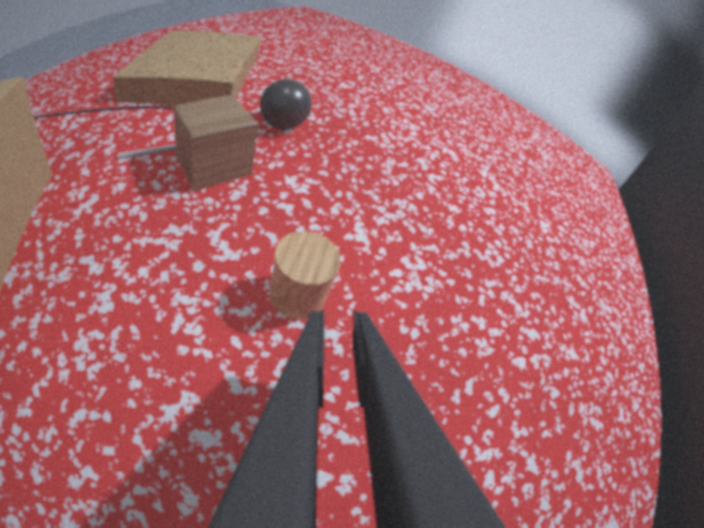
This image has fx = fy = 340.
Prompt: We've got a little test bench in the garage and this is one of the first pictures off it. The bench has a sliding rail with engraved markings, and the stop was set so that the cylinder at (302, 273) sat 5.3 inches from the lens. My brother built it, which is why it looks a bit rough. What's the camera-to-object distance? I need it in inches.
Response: 5.3

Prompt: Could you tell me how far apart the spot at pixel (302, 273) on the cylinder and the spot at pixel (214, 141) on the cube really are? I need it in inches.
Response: 3.8

